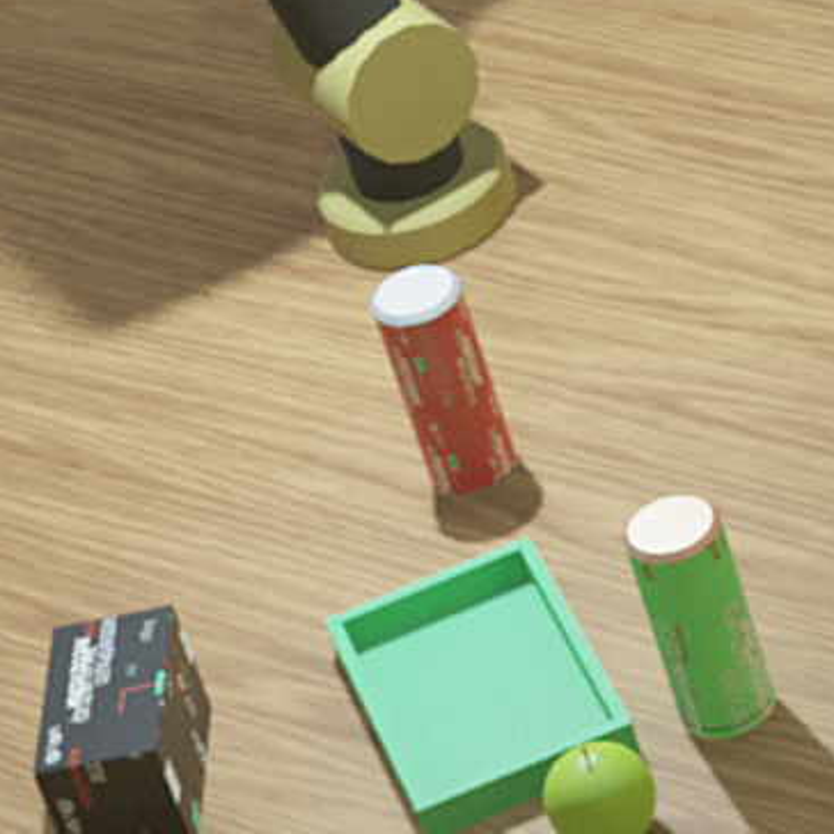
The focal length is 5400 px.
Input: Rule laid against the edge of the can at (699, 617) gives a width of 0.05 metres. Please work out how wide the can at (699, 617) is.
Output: 0.05 metres.
